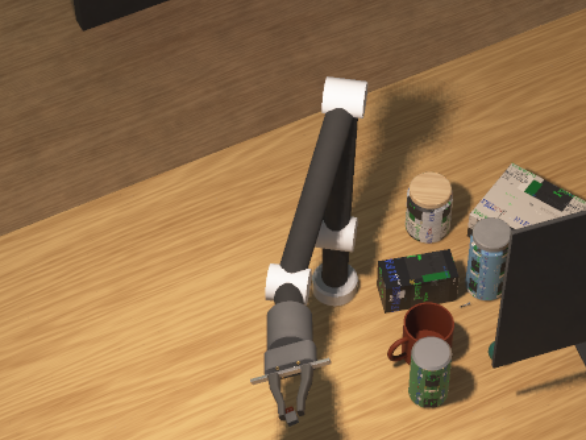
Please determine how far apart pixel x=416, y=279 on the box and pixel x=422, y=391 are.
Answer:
About 0.21 m.
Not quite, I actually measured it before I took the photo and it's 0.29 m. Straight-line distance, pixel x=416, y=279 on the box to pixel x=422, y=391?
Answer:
0.29 m.
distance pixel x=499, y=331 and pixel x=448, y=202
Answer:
About 0.51 m.
